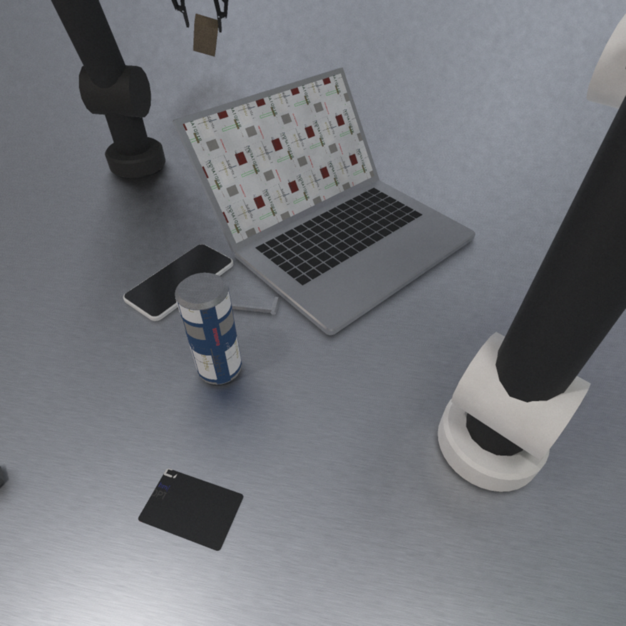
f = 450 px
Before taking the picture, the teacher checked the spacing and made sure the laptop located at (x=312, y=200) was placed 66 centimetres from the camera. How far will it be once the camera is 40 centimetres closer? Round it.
26 centimetres

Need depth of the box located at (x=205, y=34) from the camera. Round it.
About 100 centimetres

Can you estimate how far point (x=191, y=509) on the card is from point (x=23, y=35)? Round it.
About 148 centimetres

